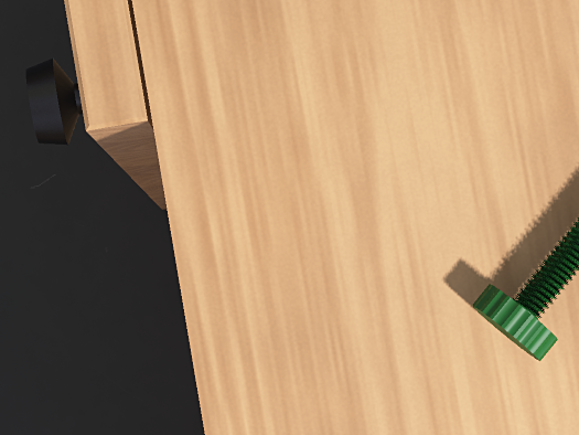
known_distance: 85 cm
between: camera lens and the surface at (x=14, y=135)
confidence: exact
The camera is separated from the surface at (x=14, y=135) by 85 cm.
